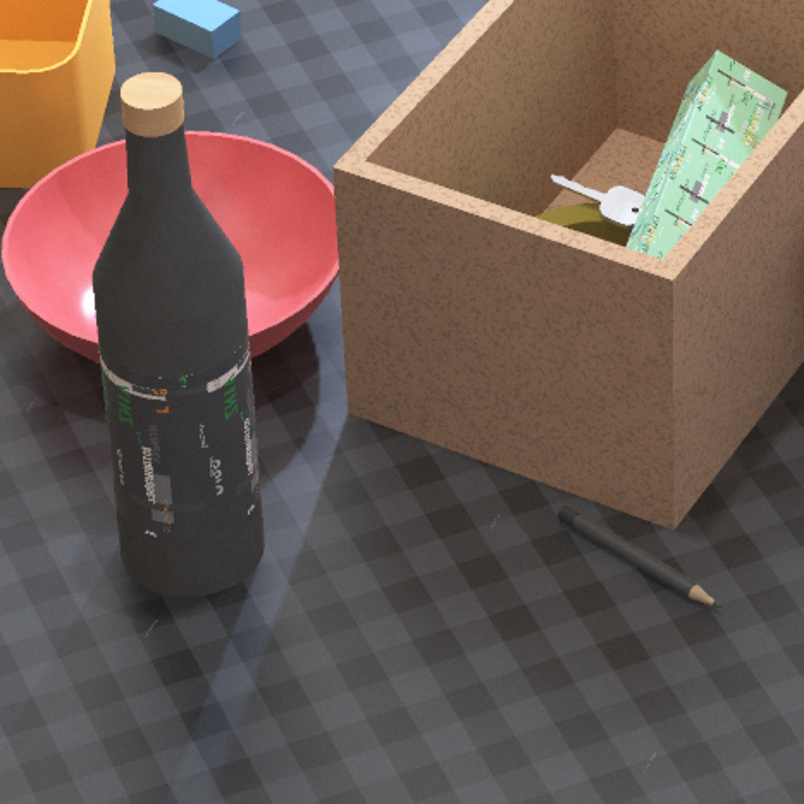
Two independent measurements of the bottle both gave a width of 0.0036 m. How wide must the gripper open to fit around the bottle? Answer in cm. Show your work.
0.0036 m can't be right, so I'll go by the picture.
Depth: about 221.0 cm
Endpoints: (99, 340), (246, 328)
Size in the image = sqrt((246 - 99)^2 + (340 - 328)^2) = 147 px
Focal length: about 4420 px
Real size = depth * size in the image / focal length = 221.0 * 147 / 4420 = 7.3 cm
